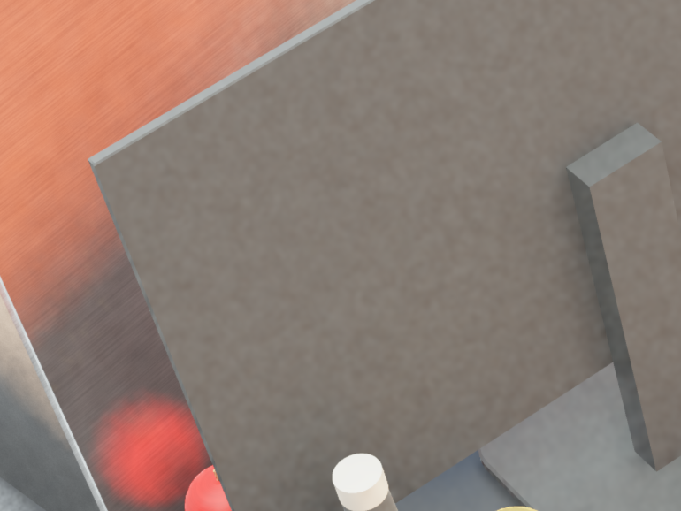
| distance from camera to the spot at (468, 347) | 5.6 feet |
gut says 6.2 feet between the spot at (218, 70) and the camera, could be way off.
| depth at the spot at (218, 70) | 5.7 feet |
